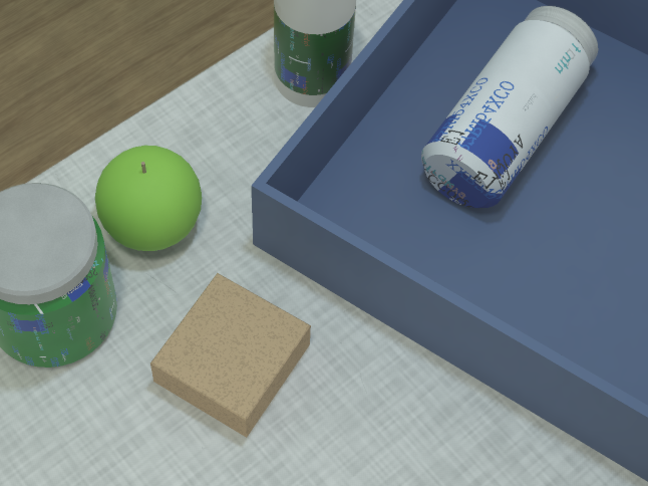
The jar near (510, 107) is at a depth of 880 mm.
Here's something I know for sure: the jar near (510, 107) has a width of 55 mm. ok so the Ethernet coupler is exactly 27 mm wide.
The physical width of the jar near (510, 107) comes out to 55 mm.
